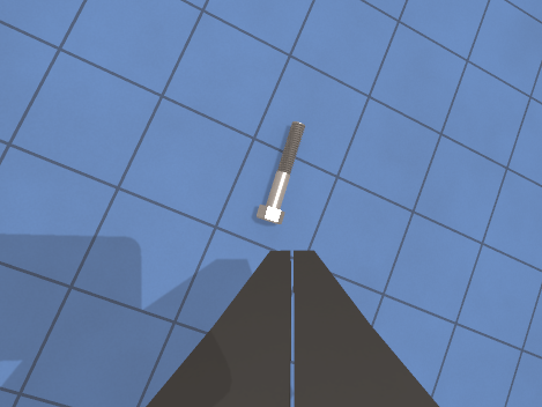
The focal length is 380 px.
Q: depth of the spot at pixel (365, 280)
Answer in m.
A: Relative to the camera, the spot at pixel (365, 280) sits at a depth of 0.16 m.
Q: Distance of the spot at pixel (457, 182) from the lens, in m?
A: Along the camera's viewing axis, the spot at pixel (457, 182) is 0.17 m out.
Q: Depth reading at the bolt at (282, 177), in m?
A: In camera coordinates, the bolt at (282, 177) has a depth of 0.15 m.
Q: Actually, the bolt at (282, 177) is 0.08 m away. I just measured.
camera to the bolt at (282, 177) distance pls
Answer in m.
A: The camera sees the bolt at (282, 177) at a depth of 0.08 m.
